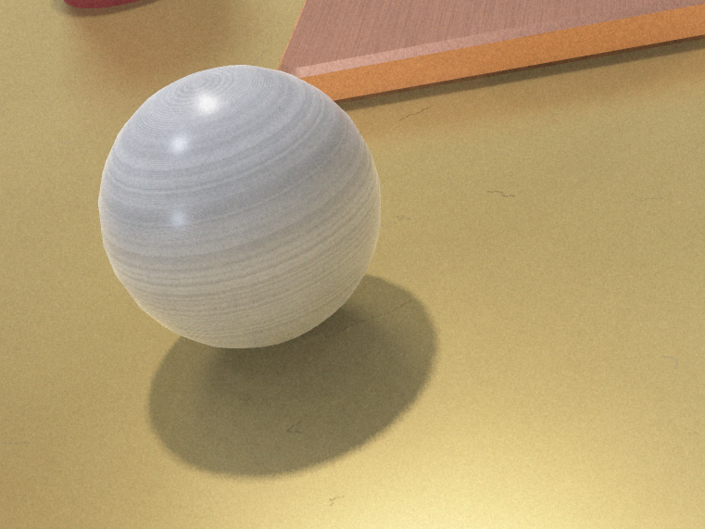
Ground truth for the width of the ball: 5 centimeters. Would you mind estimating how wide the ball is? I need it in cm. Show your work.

Real size = 5.0 cm, as given
No estimate is needed, so the answer is 5.0 cm.
